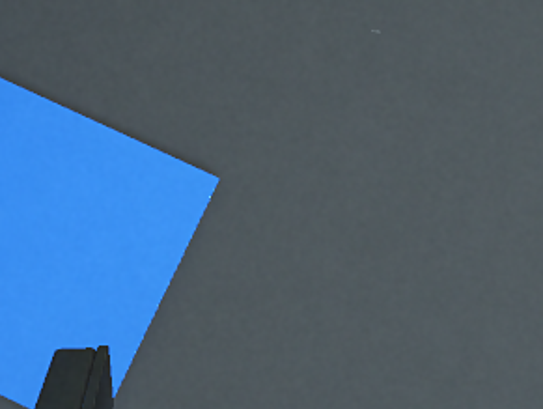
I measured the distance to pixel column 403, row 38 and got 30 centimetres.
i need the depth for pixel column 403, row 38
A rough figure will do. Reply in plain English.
The camera sees pixel column 403, row 38 at a depth of 30 centimetres.
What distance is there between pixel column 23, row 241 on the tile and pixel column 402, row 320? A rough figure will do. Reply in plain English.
The segment joining pixel column 23, row 241 on the tile and pixel column 402, row 320 has a length of 12 centimetres.
